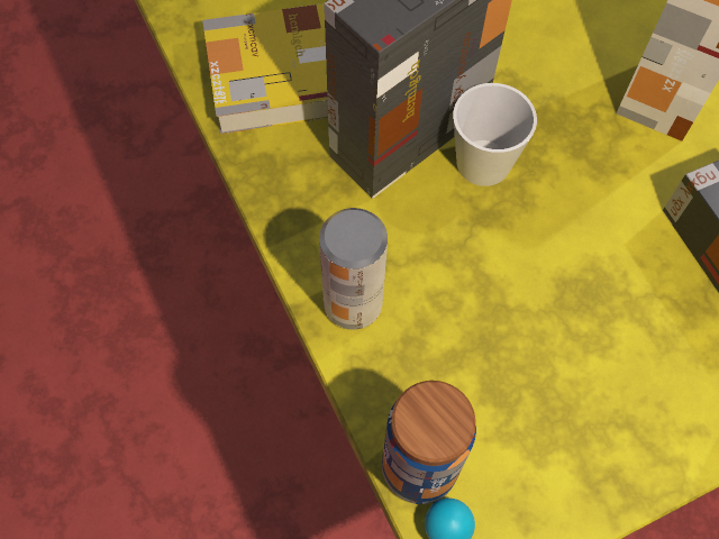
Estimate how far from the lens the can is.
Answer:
The scene depth at the can is 0.688 m.
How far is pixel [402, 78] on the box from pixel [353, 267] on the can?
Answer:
Measured in 3D, the distance from pixel [402, 78] on the box to pixel [353, 267] on the can is 0.161 m.
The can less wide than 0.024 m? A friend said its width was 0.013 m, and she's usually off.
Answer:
no
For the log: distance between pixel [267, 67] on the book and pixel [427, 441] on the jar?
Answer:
The vector from pixel [267, 67] on the book to pixel [427, 441] on the jar has a length of 0.44 m.
